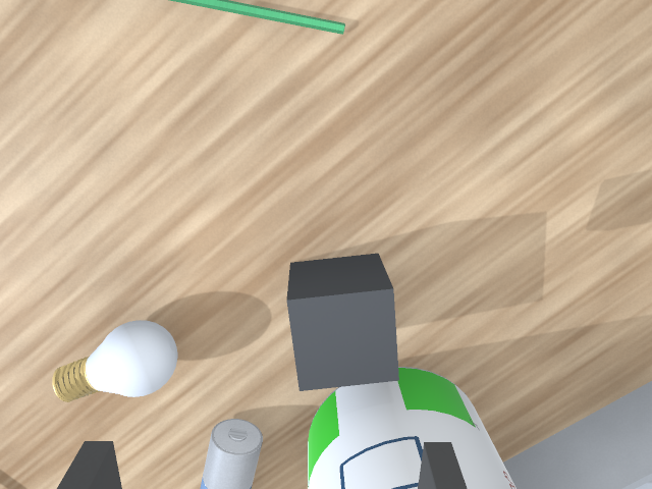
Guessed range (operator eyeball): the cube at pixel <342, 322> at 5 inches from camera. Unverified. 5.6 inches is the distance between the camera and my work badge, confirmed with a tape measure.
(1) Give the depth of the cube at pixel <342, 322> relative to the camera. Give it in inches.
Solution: 6
